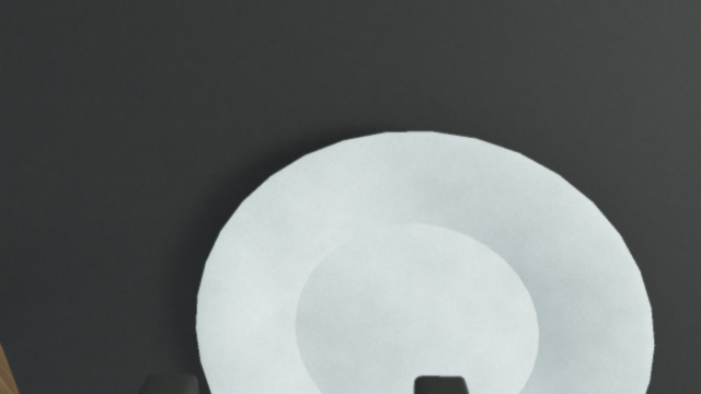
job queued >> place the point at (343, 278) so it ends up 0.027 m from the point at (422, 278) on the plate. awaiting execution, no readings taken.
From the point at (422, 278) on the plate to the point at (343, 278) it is 0.03 m.
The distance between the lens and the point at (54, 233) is 0.237 m.
